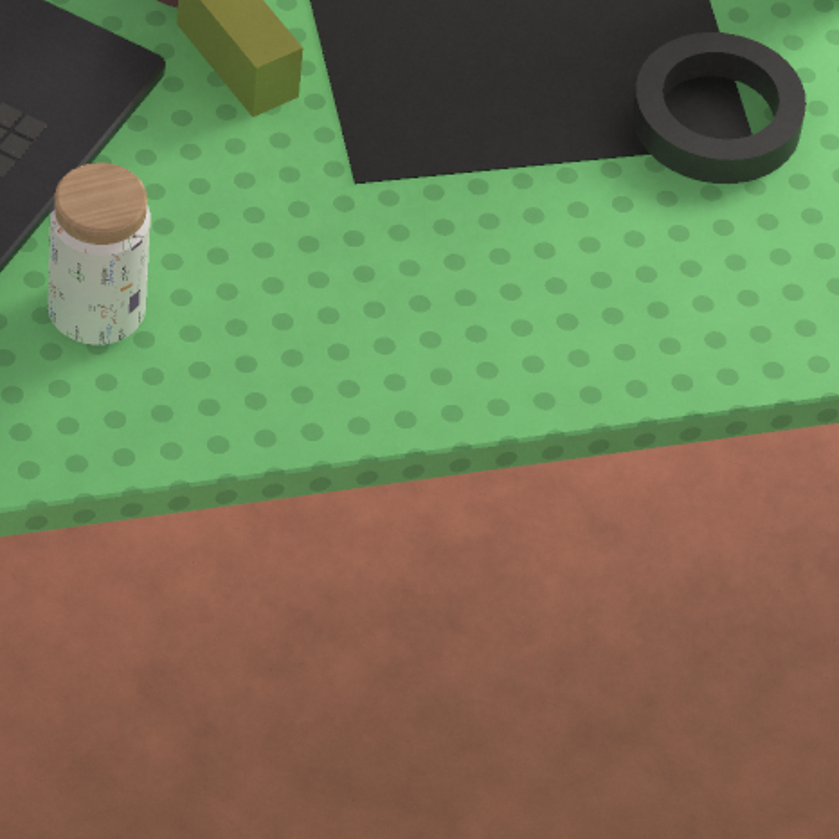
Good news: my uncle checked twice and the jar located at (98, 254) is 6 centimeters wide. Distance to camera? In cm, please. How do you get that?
True size = 6.0 cm (from the question)
Edges: (49, 253), (148, 253)
Size in pixels = 148 − 49 = 99 px
Focal length ≈ 4890 px
Distance from the camera = focal length × true size ÷ size in pixels = 4890 × 6.0 ÷ 99 = 296.4 cm
